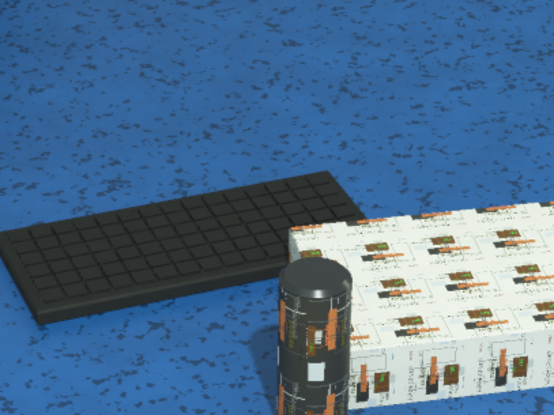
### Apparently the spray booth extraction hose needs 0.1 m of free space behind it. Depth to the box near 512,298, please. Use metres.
1.84 m

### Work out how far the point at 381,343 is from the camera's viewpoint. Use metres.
1.78 m

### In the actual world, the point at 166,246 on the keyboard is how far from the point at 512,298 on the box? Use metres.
0.3 m

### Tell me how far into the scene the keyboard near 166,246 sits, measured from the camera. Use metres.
1.97 m

